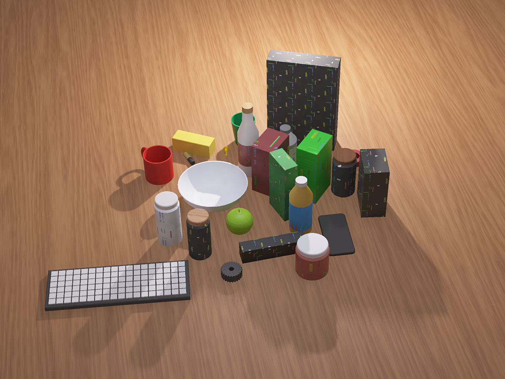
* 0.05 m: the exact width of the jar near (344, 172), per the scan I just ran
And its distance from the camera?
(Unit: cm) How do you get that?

True size ≈ 5.0 cm (as stated)
Endpoints: (332, 172), (355, 173)
Size in the image = √((355 − 332)² + (173 − 172)²) = 23 px
Focal length ≈ 960 px
Distance = focal length × true size ÷ size in the image = 960 × 5.0 ÷ 23 = 208.7 cm
